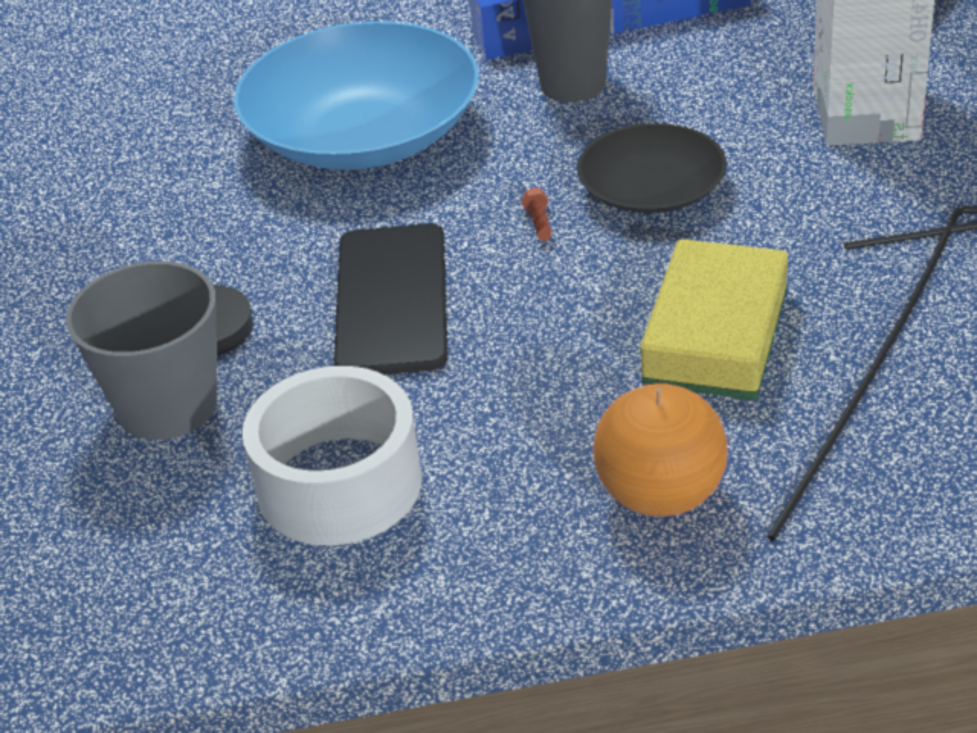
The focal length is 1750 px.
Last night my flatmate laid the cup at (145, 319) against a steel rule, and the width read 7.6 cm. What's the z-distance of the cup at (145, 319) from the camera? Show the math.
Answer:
True size = 7.6 cm, as given
Endpoints: (80, 352), (216, 349)
Apparent size = sqrt((216 - 80)^2 + (352 - 349)^2) = 136 px
Distance = focal length * true size / apparent size = 1750 * 7.6 / 136 = 97.8 cm
